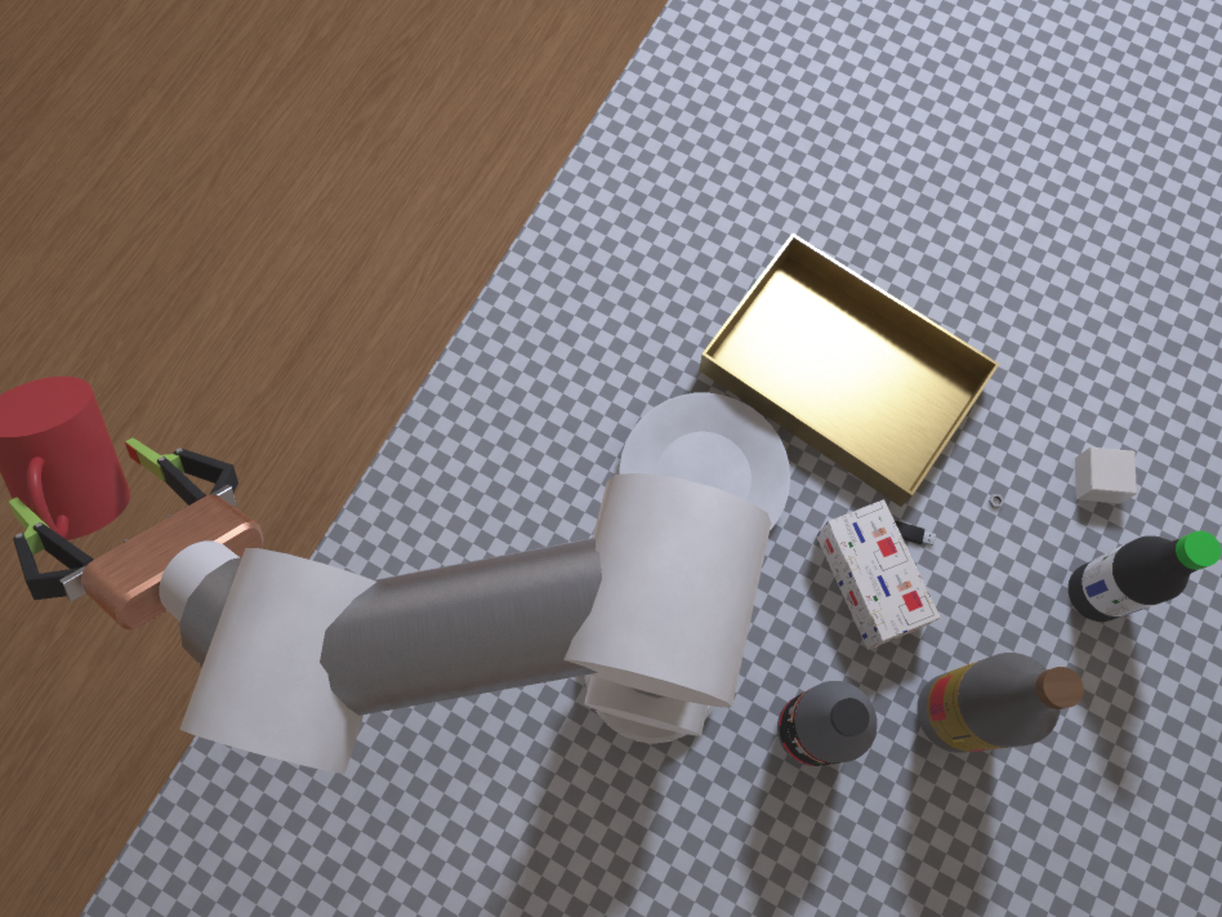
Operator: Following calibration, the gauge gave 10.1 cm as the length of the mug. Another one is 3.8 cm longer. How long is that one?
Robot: That comes to 13.9 cm.
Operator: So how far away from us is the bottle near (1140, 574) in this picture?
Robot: That's 82.5 cm.
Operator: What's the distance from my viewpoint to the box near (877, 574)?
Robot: That's 89.3 cm.
